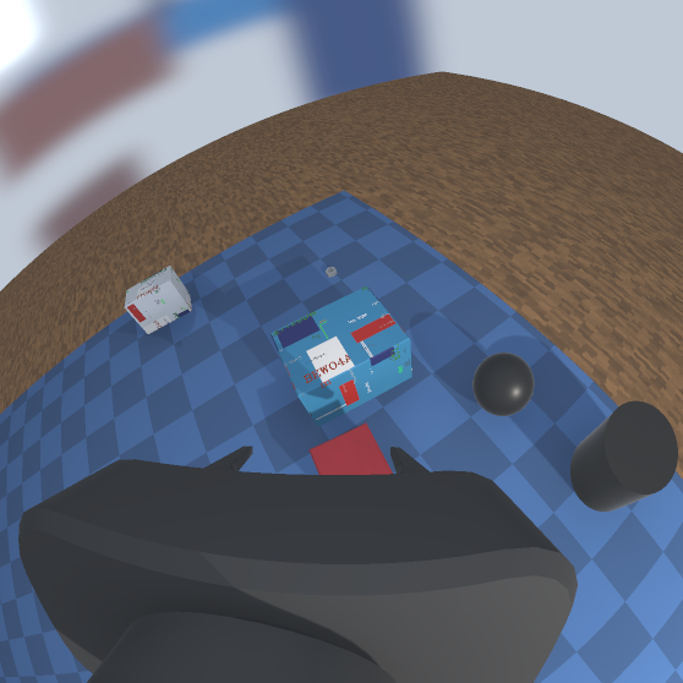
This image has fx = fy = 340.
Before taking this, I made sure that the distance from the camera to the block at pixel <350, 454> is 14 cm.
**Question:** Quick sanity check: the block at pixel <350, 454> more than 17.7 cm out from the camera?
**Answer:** No.

